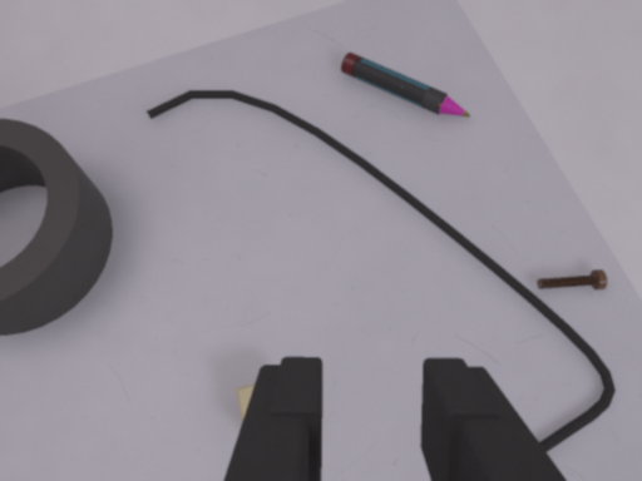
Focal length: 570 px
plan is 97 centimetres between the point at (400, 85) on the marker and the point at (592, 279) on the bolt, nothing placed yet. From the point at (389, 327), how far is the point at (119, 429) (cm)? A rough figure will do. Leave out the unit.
15
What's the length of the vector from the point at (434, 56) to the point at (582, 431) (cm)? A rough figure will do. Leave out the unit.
24
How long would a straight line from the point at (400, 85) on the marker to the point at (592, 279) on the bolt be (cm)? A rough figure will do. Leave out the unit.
16
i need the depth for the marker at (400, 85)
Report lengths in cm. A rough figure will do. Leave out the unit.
36
